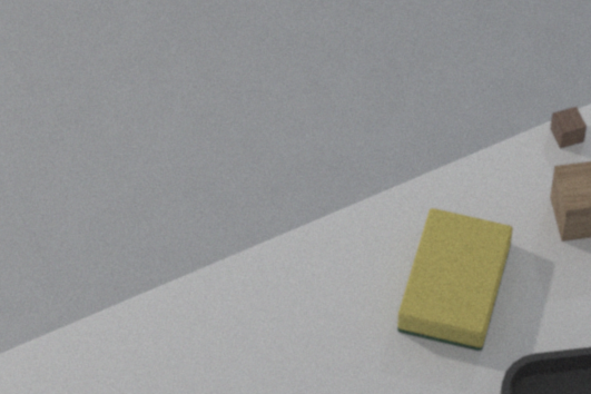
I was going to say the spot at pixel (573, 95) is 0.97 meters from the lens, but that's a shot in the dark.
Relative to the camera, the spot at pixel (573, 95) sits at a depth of 2.8 meters.
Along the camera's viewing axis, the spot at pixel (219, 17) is 2.88 meters out.
